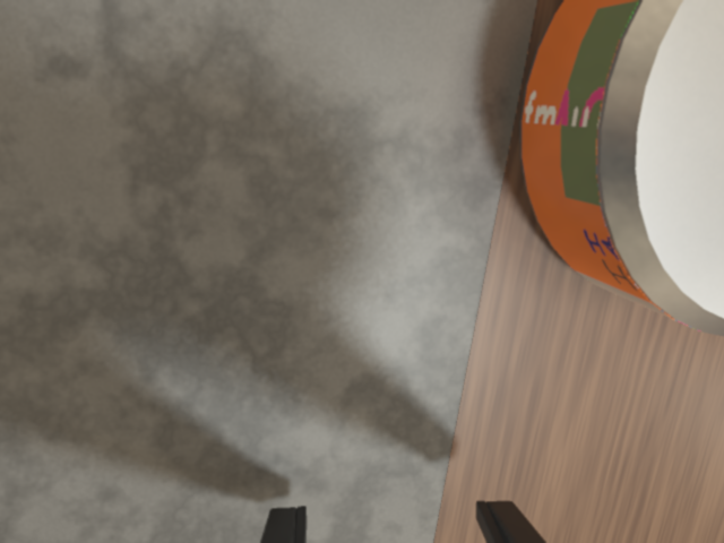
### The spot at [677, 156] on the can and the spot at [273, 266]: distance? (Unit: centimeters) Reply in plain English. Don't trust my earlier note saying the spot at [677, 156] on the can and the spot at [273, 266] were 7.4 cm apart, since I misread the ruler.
That's roughly 7.8 cm.

